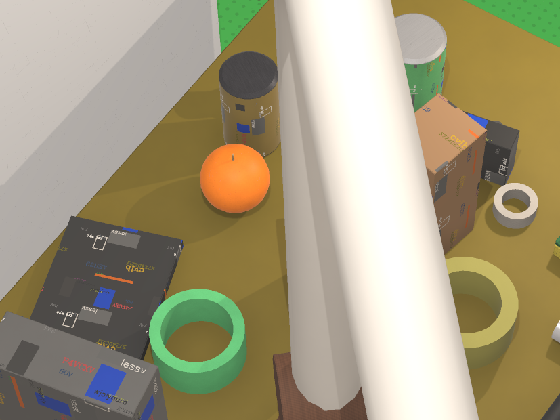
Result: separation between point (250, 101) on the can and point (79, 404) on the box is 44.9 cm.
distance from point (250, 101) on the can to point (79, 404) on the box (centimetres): 44.9
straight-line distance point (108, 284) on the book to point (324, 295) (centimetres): 46.8
